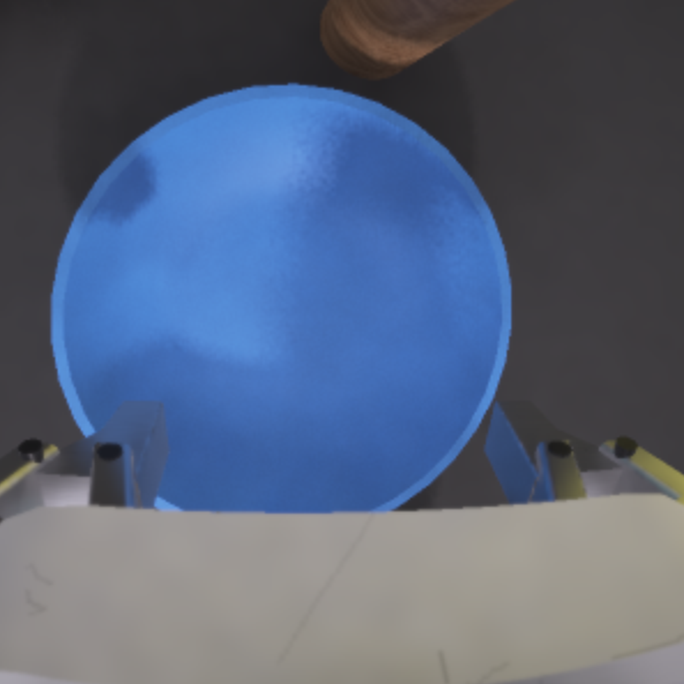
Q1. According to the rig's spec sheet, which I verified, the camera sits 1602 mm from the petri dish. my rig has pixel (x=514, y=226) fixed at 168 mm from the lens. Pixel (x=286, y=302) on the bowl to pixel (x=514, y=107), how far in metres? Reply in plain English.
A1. 0.093 metres

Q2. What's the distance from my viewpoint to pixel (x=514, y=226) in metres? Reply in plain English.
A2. 0.168 metres.

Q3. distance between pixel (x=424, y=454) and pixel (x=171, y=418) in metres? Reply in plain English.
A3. I get 0.07 metres.

